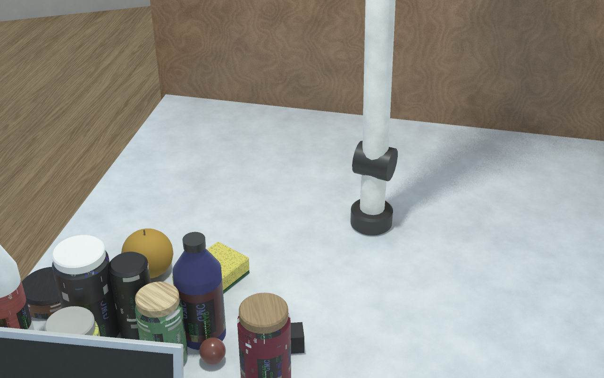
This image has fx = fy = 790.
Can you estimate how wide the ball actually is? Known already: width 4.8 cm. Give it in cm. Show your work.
Physical size = 4.8 cm (from the question)
There's nothing to calculate: the width is 4.8 cm.
